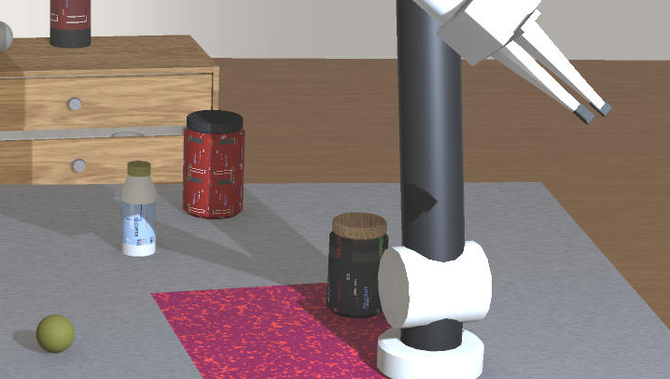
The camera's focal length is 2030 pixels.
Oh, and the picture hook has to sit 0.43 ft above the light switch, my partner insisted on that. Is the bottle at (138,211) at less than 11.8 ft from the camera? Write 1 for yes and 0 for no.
1
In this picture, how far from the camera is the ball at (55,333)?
7.4 ft
